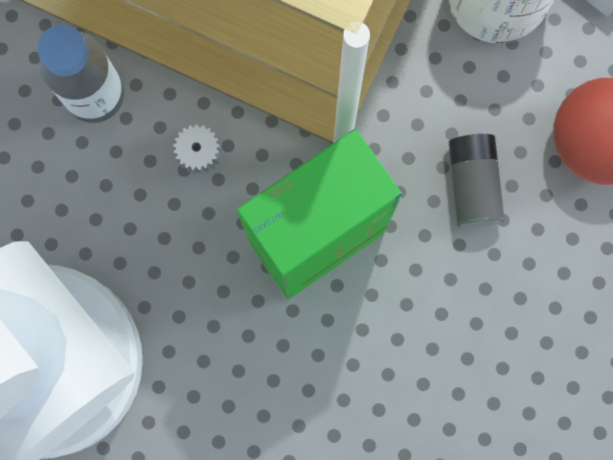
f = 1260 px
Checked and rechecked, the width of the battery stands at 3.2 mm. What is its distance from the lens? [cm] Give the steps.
3.2 mm can't be right, so I'll go by the picture.
Actual size ≈ 3.2 cm
Edge pixels: (453, 182), (499, 177)
Apparent size = √((499 − 453)² + (182 − 177)²) = 46 px
Distance = focal length × actual size / apparent size = 1260 × 3.2 / 46 = 87.7 cm
